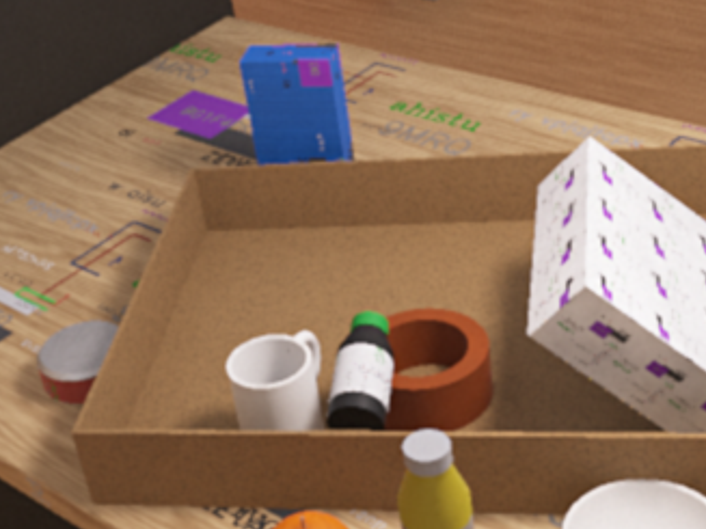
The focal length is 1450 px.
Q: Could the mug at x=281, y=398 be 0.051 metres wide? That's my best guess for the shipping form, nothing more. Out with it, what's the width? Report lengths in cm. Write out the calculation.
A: Depth: about 112.0 cm
Edge pixels: (233, 386), (317, 381)
Size in the image = sqrt((317 - 233)^2 + (386 - 381)^2) = 84 px
Actual size = depth * size in the image / focal length = 112.0 * 84 / 1450 = 6.5 cm
